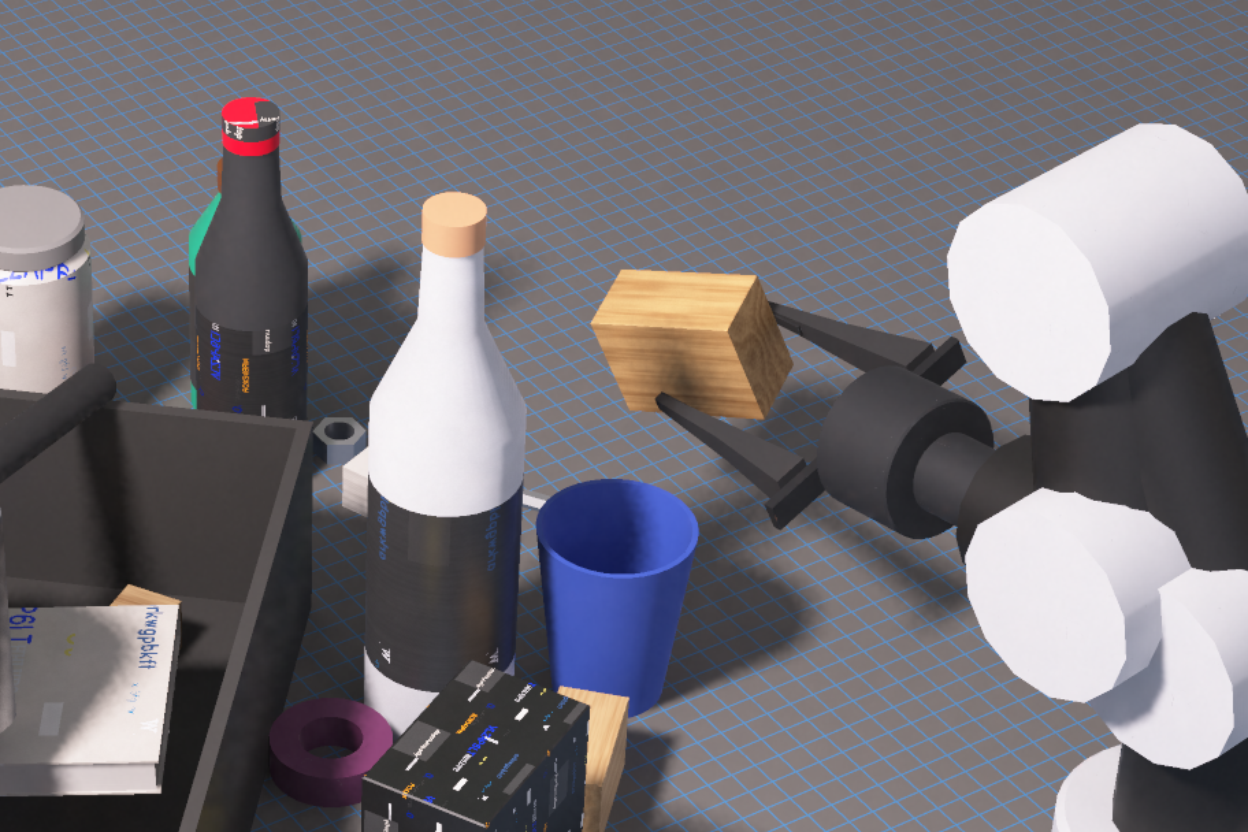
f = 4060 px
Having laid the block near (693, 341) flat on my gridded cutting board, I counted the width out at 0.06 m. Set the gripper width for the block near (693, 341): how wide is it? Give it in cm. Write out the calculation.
Physical span ~ 6.0 cm (given)
No estimate is needed, so the answer is 6.0 cm.
